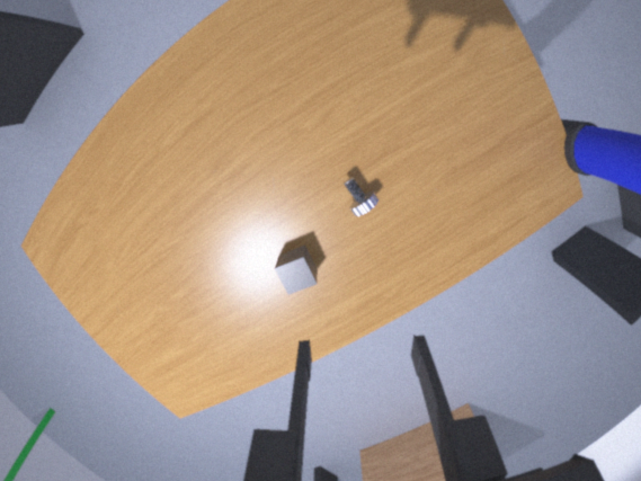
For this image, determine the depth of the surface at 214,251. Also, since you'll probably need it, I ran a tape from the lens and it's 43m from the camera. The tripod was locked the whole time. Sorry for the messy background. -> Roughly 0.45m. The 43m figure must have the wrong number or unit.
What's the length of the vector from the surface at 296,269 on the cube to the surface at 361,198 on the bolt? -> 0.124m
